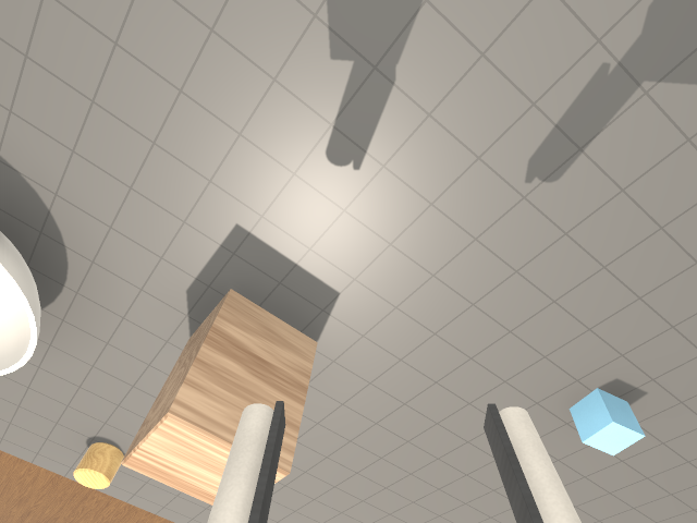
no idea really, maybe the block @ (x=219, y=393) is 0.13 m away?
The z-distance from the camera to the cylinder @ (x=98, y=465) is 0.304 m.
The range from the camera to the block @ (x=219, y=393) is 0.18 m.
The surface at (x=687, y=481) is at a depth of 0.279 m.
